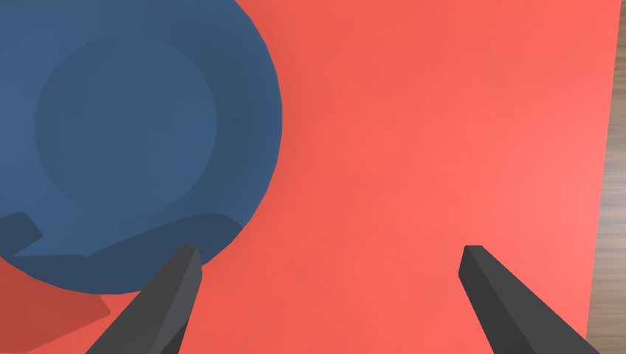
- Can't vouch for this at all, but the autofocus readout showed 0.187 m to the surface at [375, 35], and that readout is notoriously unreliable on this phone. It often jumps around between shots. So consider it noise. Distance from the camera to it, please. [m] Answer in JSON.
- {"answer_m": 0.267}
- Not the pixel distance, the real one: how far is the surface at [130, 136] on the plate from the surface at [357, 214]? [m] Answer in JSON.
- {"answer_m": 0.165}
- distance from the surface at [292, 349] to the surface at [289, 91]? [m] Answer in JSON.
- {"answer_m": 0.176}
